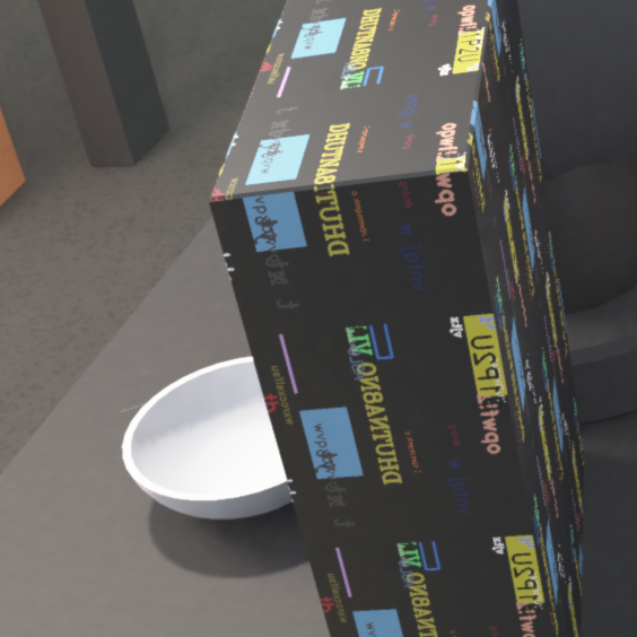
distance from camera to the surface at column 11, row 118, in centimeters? Looks like 315.9 centimeters.
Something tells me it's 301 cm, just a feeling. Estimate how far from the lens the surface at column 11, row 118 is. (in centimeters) Around 315.9 centimeters.
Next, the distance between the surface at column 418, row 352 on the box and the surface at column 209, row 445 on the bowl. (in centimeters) They're about 27.3 centimeters apart.
